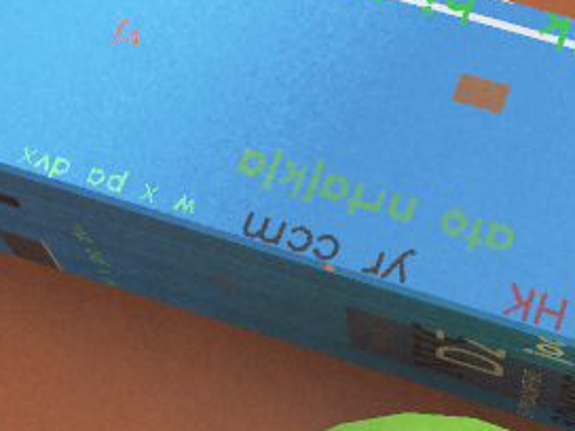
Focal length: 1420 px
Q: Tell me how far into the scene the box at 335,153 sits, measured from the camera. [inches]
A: The box at 335,153 is at a depth of 7.5 in.
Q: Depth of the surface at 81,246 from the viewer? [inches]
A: The distance from the camera to the surface at 81,246 is 8.5 in.
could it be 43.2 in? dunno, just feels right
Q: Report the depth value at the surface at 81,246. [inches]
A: The scene depth at the surface at 81,246 is 8.5 in.
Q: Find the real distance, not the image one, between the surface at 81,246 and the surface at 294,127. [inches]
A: The straight-line distance between the surface at 81,246 and the surface at 294,127 is 1.6 in.
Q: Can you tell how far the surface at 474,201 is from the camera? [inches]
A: Measured from the camera, the surface at 474,201 is 7.4 in away.
